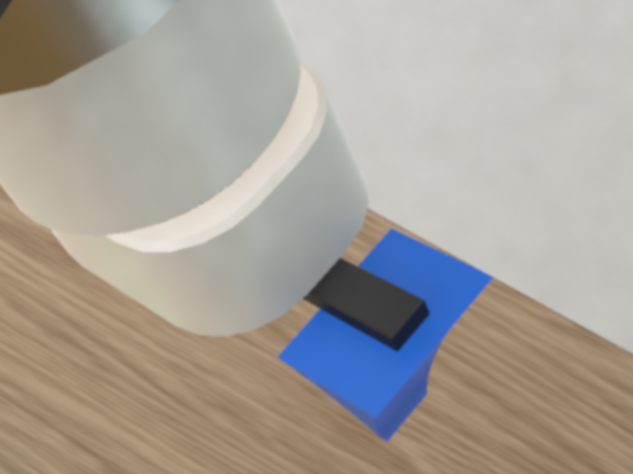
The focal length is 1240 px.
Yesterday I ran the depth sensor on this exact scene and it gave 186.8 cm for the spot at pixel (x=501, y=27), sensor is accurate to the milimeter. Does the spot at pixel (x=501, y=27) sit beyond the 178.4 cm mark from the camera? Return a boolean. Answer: true
